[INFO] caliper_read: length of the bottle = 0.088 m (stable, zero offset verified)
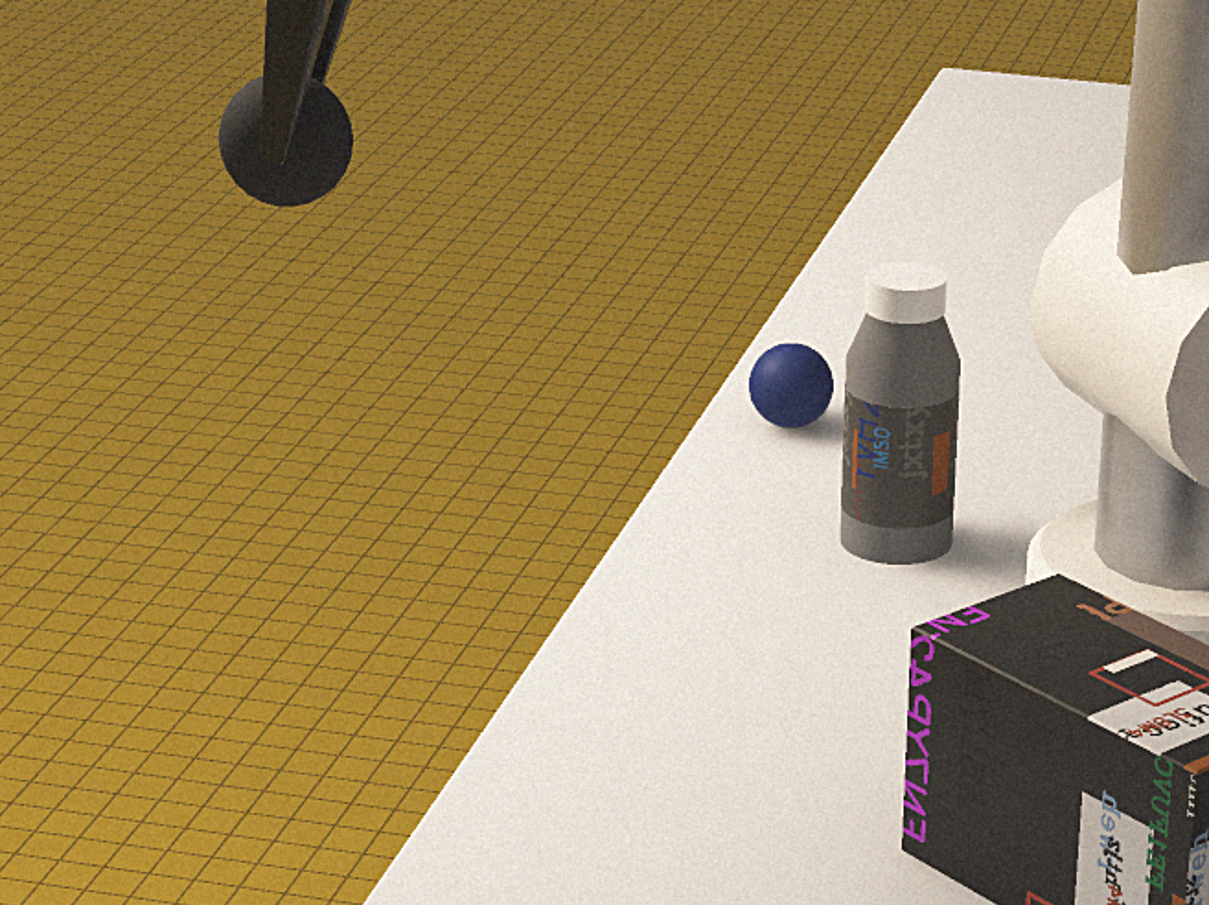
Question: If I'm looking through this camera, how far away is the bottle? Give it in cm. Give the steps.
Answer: Actual span = 8.8 cm (given)
Edges: (895, 564), (907, 262)
Apparent span = sqrt((907 - 895)^2 + (564 - 262)^2) = 302 px
Focal length: about 3630 px
Distance from the camera = focal length * actual span / apparent span = 3630 * 8.8 / 302 = 105.8 cm
